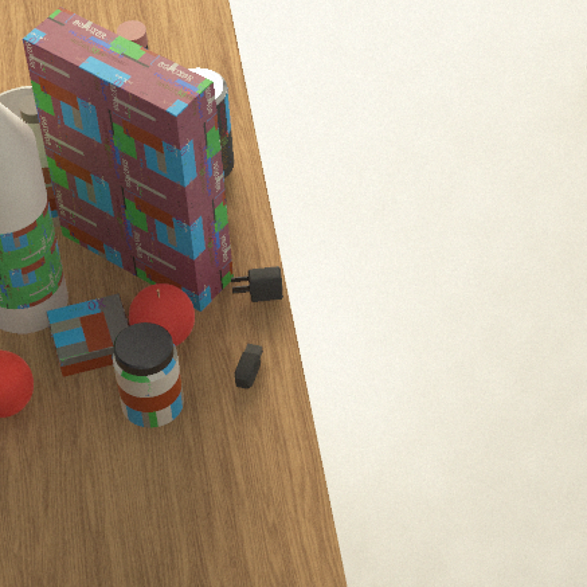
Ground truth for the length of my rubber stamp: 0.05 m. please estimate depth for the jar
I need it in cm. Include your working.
Physical size ≈ 10.8 cm
Endpoints: (139, 322), (156, 426)
Size in pixels = √((156 − 139)² + (426 − 322)²) = 105 px
Focal length ≈ 1850 px
Depth = focal length × physical size / size in pixels = 1850 × 10.8 / 105 = 190.3 cm
